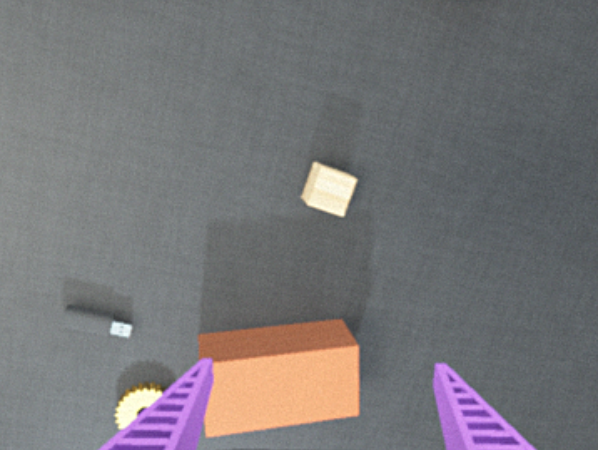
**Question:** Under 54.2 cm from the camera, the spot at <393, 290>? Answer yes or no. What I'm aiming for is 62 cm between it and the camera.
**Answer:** yes

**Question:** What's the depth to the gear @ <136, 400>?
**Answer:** 38.6 cm

